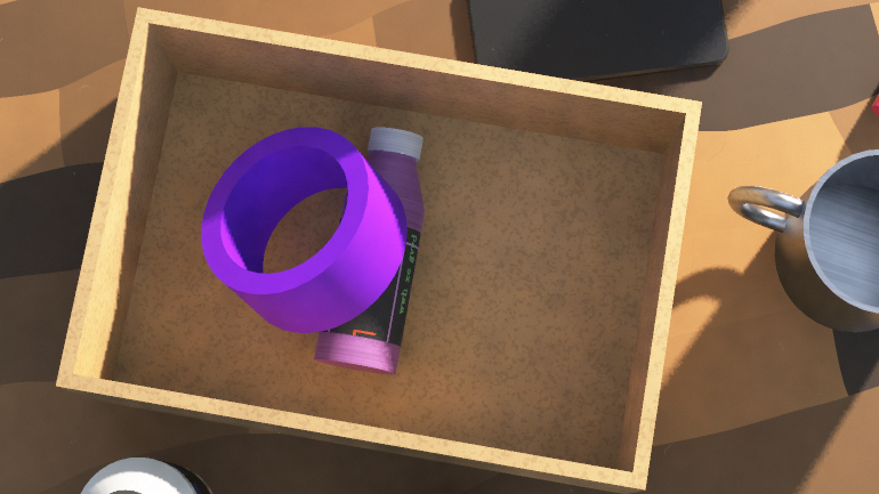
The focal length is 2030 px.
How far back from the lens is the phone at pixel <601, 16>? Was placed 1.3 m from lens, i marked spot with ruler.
1.3 m
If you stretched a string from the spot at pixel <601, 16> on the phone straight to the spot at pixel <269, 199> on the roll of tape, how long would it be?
0.244 m
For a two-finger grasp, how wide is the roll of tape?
0.121 m
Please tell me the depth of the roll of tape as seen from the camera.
1.232 m
